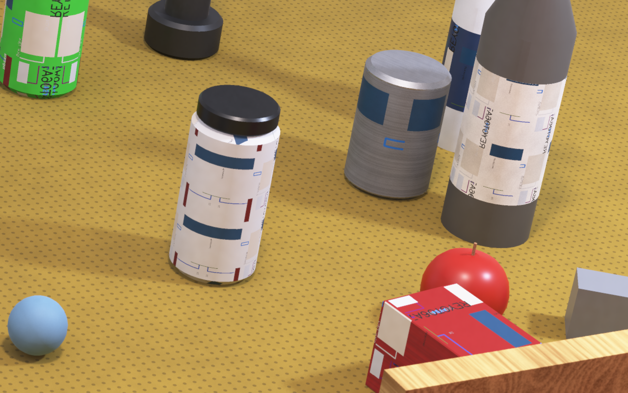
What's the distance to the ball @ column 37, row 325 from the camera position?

1.75 metres

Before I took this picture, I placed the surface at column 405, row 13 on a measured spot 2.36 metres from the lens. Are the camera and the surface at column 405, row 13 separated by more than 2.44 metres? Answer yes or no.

no

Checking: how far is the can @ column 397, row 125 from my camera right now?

1.96 metres

